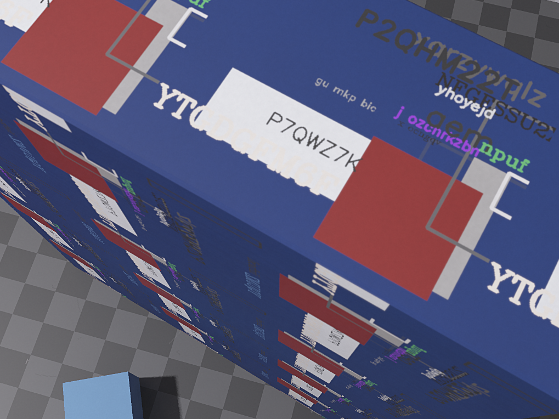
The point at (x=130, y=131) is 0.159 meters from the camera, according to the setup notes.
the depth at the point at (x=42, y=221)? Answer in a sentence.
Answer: That's 0.378 meters.
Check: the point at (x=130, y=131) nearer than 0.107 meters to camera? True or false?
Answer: false
